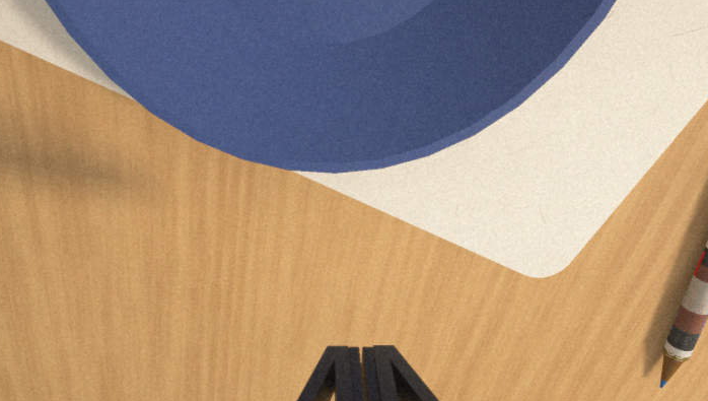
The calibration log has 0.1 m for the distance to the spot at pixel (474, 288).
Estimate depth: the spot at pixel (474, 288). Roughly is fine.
0.1 m.
